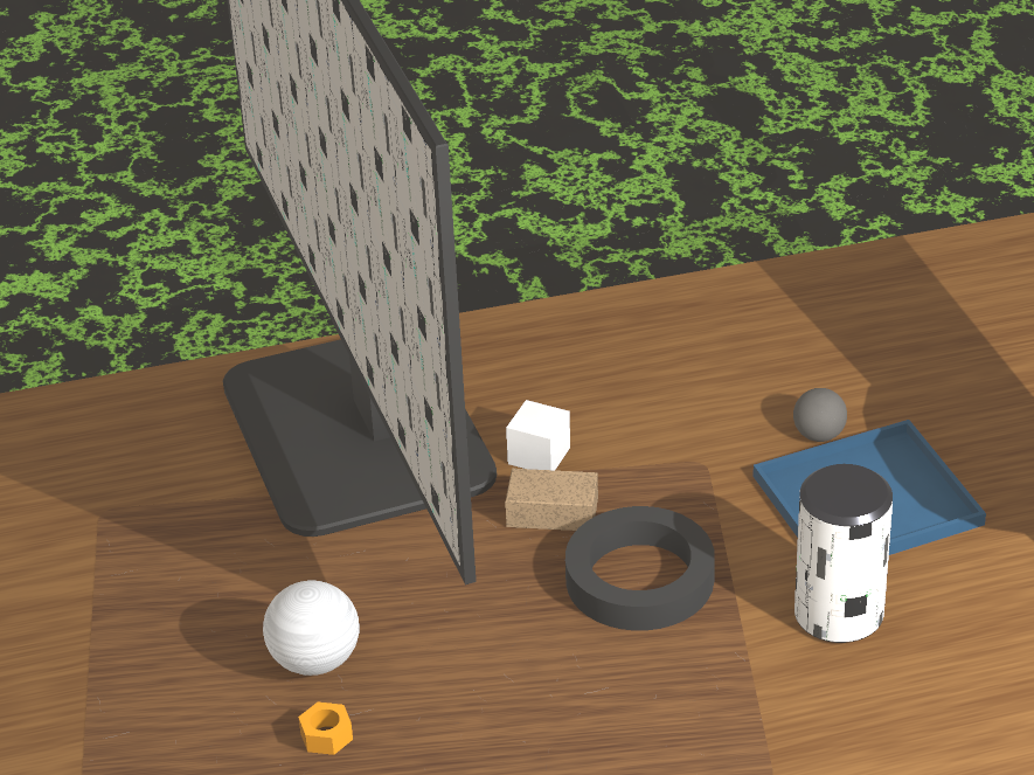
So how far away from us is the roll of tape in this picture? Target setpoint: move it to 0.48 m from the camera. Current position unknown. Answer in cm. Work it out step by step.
True size: about 10.9 cm
Edges: (566, 568), (714, 568)
Size in the image = 714 - 566 = 148 px
Focal length: about 2560 px
Distance = focal length * true size / size in the image = 2560 * 10.9 / 148 = 188.5 cm
